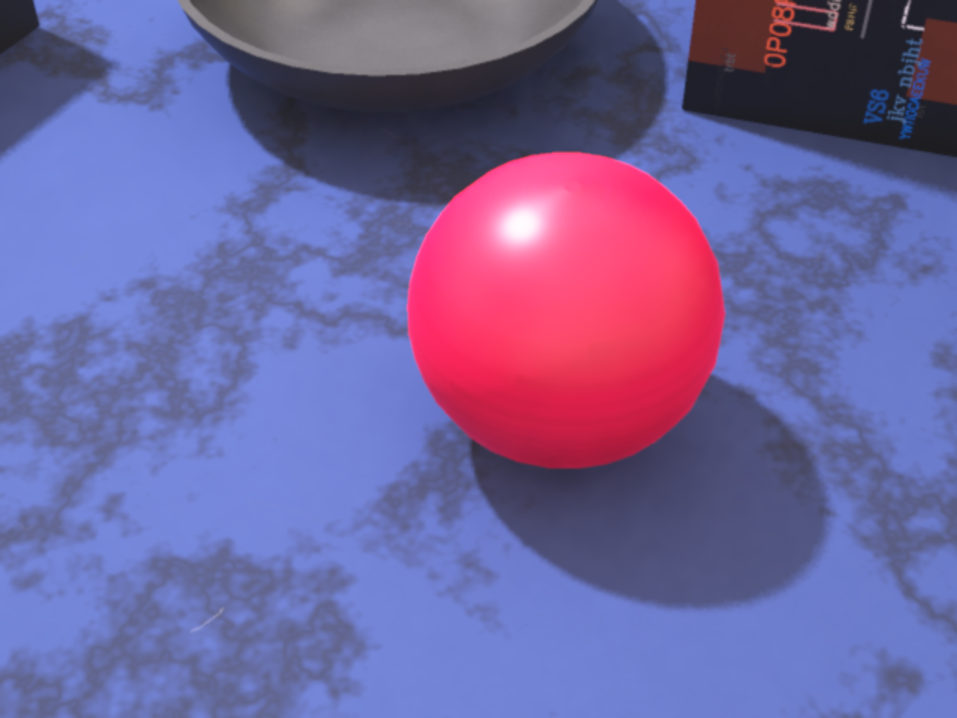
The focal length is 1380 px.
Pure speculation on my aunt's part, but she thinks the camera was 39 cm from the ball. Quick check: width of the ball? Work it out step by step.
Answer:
Depth: about 28.2 cm
Opposite edges: (408, 310), (724, 310)
Span in pixels = 724 - 408 = 316 px
Physical span = depth * span in pixels / focal length = 28.2 * 316 / 1380 = 6.5 cm
